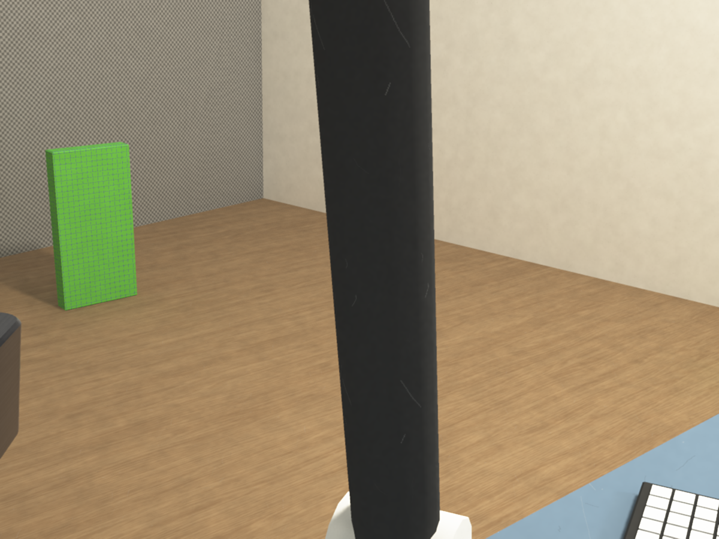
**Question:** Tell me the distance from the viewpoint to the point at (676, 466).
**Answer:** 860 mm

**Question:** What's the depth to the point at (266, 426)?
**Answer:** 2539 mm

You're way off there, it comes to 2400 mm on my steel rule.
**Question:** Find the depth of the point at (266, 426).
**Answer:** 2400 mm

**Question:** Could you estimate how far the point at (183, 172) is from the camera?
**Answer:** 4356 mm

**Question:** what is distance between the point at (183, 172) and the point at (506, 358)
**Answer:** 2105 mm

